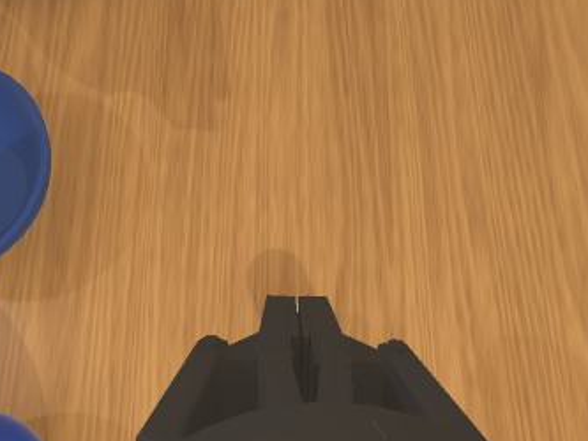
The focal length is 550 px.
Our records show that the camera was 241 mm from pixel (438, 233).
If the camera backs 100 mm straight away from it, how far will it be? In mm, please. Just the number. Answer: 341
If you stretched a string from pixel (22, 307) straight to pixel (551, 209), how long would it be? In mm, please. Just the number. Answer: 232
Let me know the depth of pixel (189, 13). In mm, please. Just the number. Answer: 269
